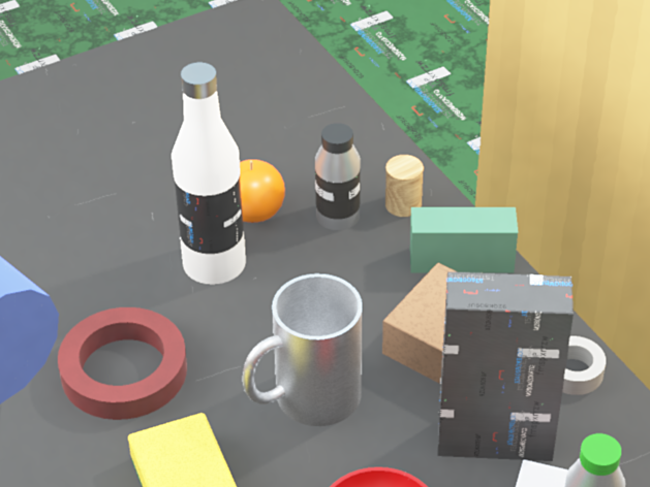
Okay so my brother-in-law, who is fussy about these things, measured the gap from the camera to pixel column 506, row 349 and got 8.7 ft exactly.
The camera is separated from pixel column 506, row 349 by 8.7 ft.
